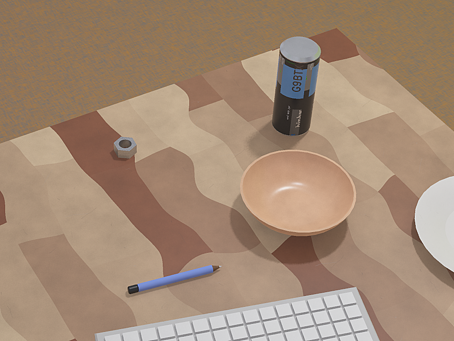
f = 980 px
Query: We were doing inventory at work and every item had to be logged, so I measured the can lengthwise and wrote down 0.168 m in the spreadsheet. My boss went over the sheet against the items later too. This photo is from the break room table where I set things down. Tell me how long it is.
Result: 0.168 m
